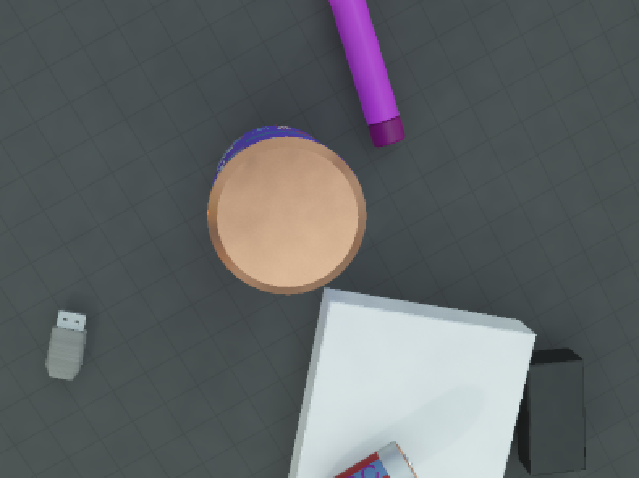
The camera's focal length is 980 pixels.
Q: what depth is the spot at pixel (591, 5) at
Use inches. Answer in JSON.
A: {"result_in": 21}
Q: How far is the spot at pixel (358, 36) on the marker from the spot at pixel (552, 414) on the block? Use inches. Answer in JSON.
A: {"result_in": 9}
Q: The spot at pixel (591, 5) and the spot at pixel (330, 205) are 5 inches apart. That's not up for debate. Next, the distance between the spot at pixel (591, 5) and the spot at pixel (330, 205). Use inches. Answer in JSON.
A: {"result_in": 5}
